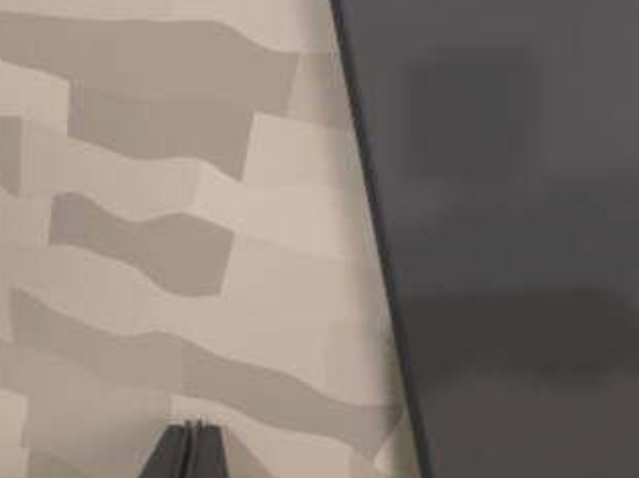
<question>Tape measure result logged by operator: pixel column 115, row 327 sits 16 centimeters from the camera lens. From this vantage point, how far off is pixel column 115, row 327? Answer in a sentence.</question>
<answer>Measured from the camera, pixel column 115, row 327 is 16 centimeters away.</answer>
